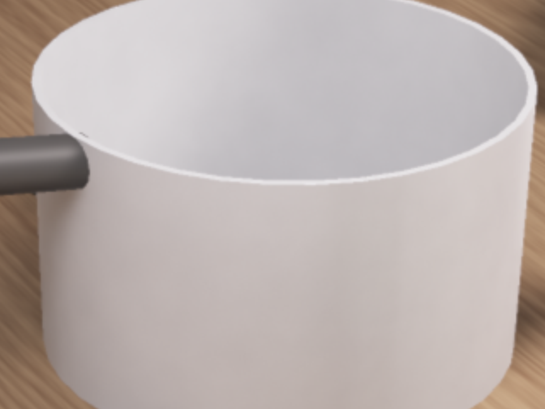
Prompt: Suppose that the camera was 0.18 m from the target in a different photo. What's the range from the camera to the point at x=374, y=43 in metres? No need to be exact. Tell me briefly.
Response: Somewhere near 1.22 m.

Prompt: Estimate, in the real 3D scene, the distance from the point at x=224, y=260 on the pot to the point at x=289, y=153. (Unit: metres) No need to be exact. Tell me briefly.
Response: Around 0.2 m, point to point.

